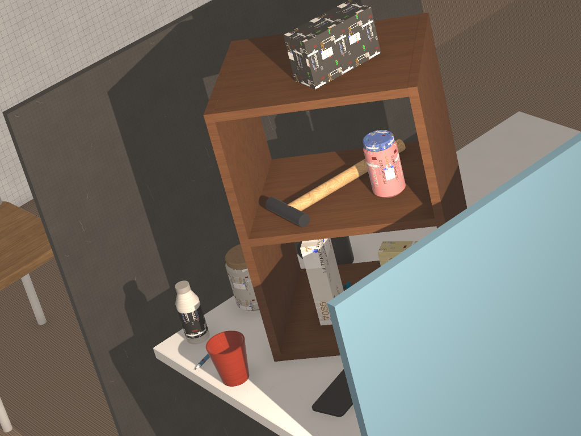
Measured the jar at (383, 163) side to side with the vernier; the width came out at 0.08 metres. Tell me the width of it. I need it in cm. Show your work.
Physical size ≈ 8.0 cm (your figure)
So the width is 8.0 cm.
